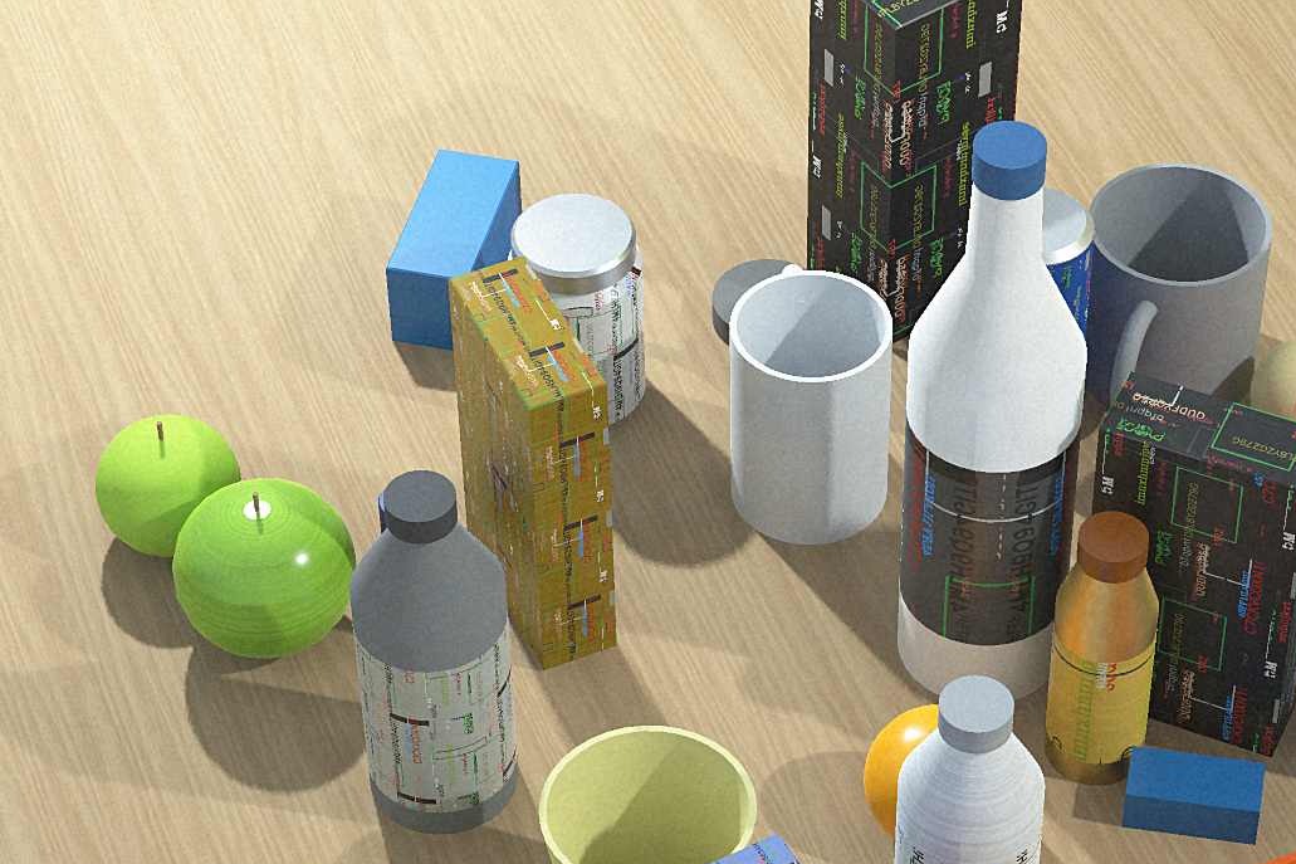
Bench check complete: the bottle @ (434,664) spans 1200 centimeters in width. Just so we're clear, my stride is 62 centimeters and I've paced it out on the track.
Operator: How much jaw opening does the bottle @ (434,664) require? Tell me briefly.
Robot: About 6 centimeters, going by the photo. Is 1200 centimeters a typo?
